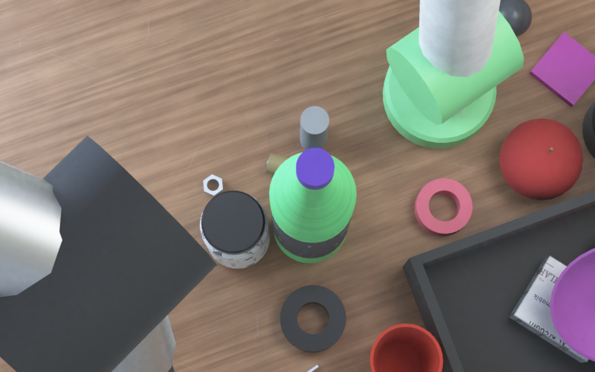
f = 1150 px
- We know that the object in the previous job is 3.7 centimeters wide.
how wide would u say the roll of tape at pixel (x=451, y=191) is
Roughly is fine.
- 6 centimeters.
